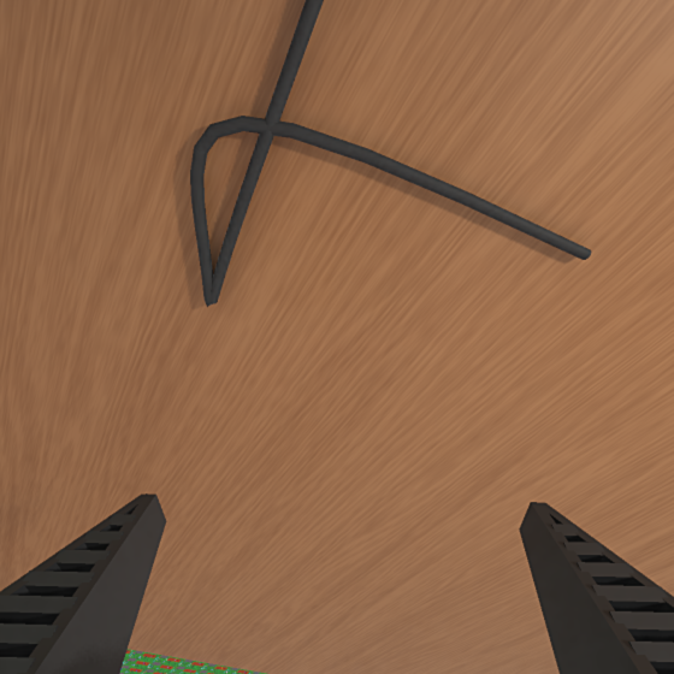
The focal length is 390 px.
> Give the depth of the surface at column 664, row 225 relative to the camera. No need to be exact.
The camera is separated from the surface at column 664, row 225 by 7 in.
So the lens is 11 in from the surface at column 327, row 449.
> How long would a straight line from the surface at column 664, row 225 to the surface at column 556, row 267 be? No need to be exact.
The distance from the surface at column 664, row 225 to the surface at column 556, row 267 is 2 in.
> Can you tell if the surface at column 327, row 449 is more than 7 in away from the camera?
yes
